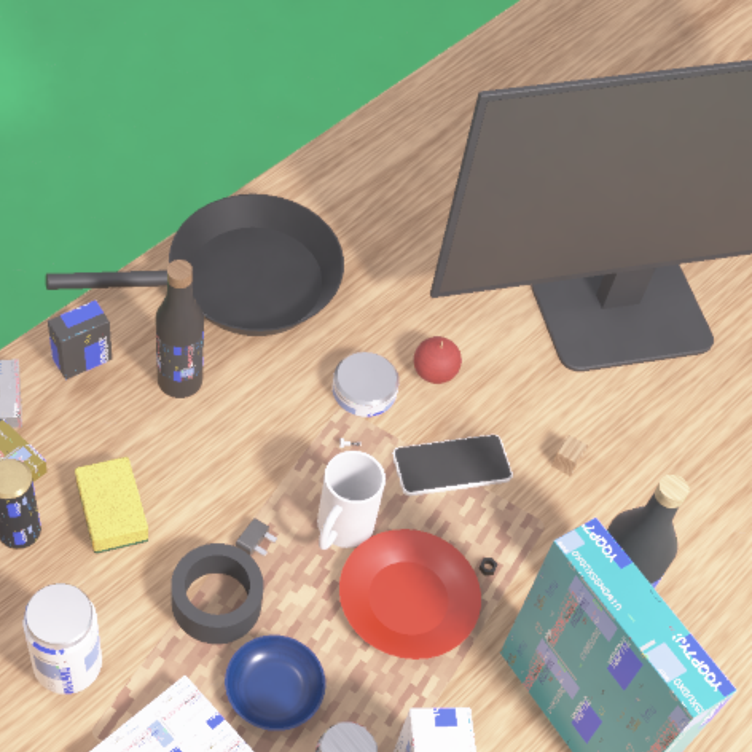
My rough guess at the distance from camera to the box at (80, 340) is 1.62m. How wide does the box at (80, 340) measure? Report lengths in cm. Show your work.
Distance from the camera ≈ 176.9 cm
Opposite edges: (52, 352), (108, 327)
Apparent size = √((108 - 52)² + (352 - 327)²) = 61 px
Focal length ≈ 1380 px
Actual size = distance from the camera × apparent size / focal length = 176.9 × 61 / 1380 = 7.8 cm
